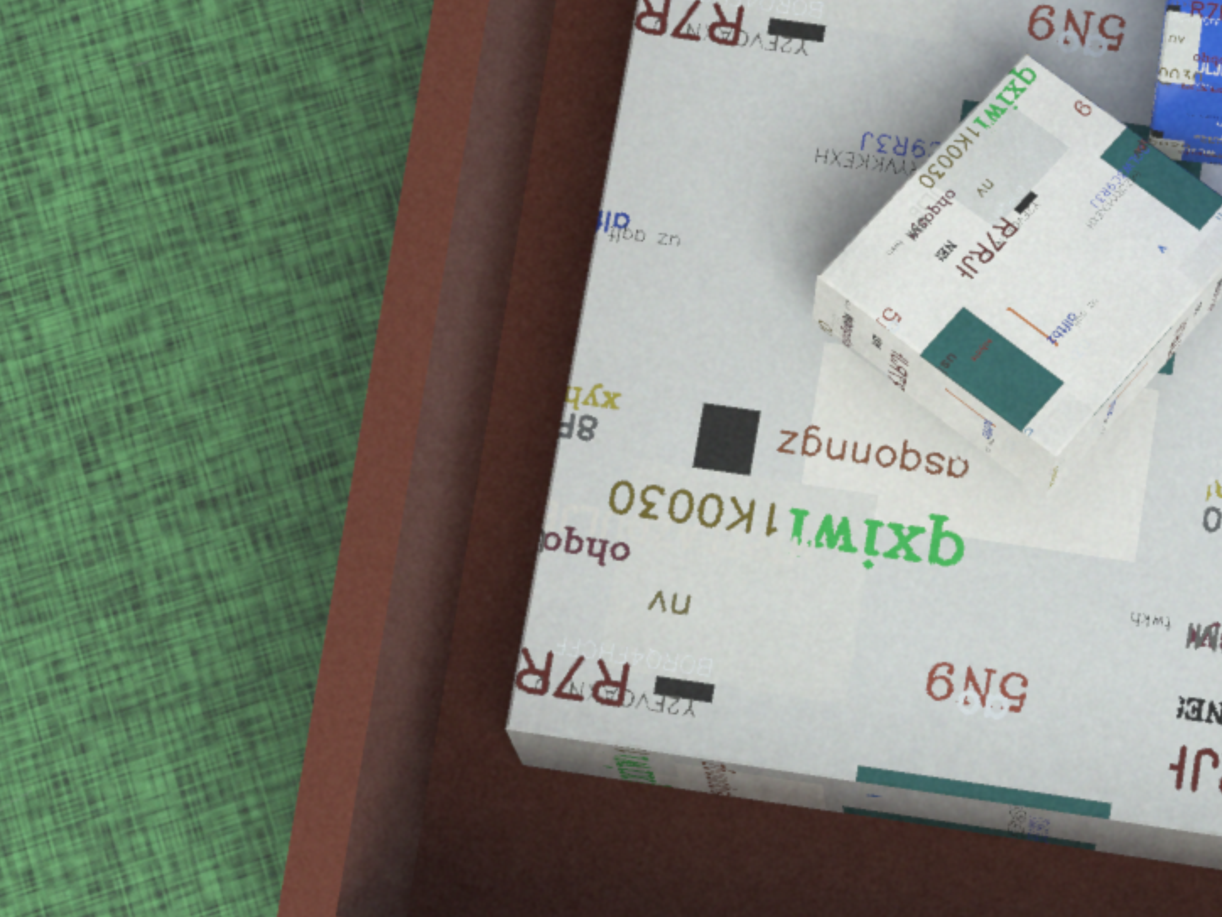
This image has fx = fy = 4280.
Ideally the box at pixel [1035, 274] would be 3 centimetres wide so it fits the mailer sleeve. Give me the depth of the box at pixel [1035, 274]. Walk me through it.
Physical size ~ 8.0 cm
Edge pixels: (918, 169), (1152, 375)
Apparent size = sqrt((1152 - 918)**2 + (375 - 169)**2) = 312 px
Depth = focal length * physical size / apparent size = 4280 * 8.0 / 312 = 109.7 cm
